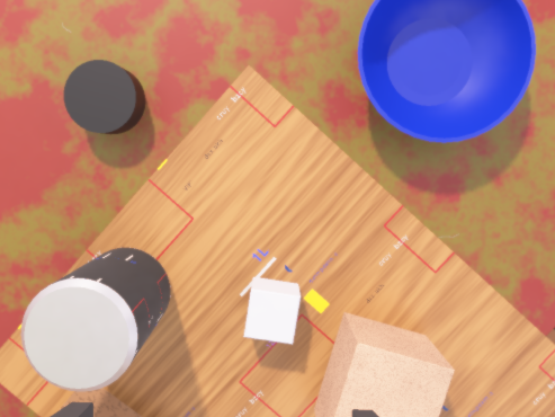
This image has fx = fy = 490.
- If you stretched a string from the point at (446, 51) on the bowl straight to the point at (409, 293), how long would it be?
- ~0.203m
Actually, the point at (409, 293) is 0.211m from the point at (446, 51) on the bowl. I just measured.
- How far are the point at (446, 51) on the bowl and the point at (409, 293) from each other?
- 0.211m
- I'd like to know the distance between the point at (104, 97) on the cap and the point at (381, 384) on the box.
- ~0.309m
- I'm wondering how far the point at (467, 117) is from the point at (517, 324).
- ~0.191m
